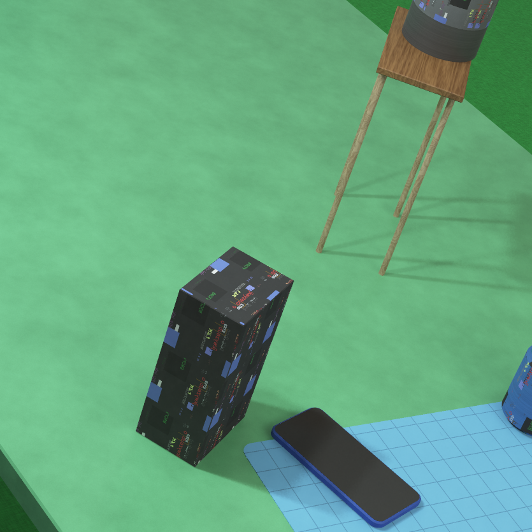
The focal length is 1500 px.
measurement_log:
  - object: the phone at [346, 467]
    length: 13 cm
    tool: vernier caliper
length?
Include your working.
True size = 13.0 cm (from the question)
No estimate is needed, so the answer is 13.0 cm.
